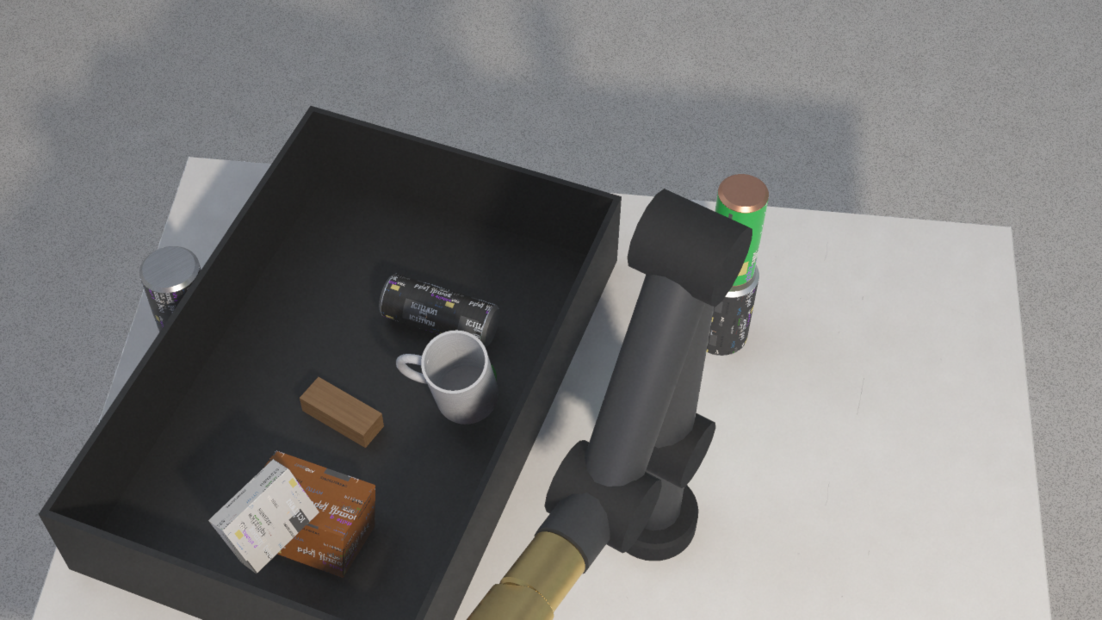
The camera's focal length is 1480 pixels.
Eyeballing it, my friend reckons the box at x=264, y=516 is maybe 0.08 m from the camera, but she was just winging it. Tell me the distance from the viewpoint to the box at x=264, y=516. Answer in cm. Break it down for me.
True size ≈ 8.9 cm
Edges: (231, 548), (298, 484)
Apparent size = √((298 − 231)² + (548 − 484)²) = 93 px
Depth = focal length × true size ÷ apparent size = 1480 × 8.9 ÷ 93 = 141.6 cm
